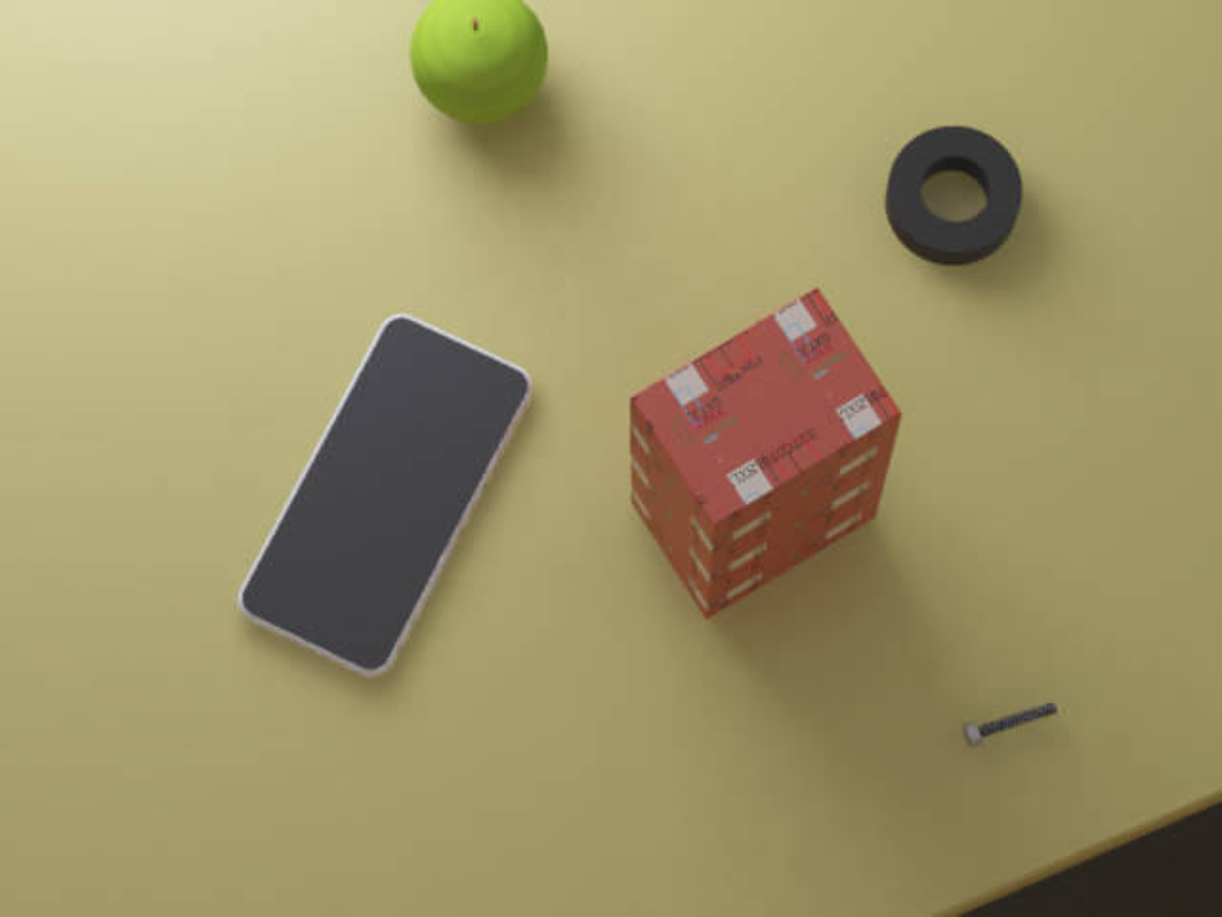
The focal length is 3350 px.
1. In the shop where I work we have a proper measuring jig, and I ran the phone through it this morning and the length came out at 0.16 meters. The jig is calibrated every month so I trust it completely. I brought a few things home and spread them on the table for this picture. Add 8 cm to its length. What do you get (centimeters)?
24 cm.
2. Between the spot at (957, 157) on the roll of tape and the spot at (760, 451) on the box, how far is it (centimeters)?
~26 cm.
